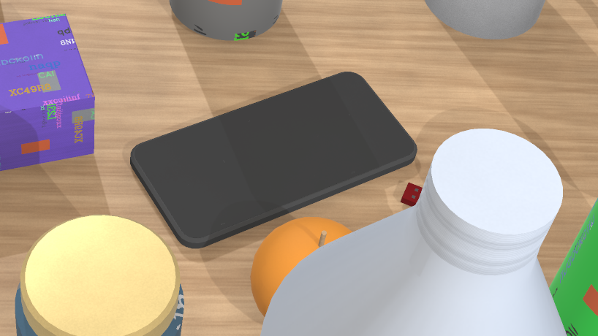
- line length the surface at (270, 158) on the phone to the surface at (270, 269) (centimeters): 10.5
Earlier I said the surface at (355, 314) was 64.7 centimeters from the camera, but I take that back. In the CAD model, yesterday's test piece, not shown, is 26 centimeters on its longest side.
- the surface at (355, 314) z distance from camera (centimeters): 29.7
